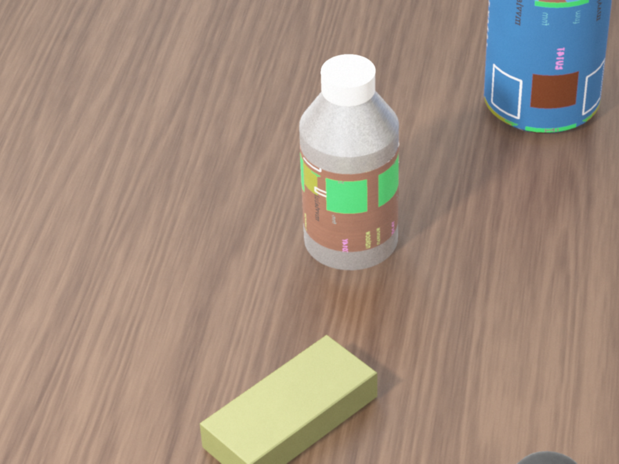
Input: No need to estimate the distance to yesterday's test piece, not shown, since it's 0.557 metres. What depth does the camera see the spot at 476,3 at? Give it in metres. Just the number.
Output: 1.183
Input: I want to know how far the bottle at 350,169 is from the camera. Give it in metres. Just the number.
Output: 0.932
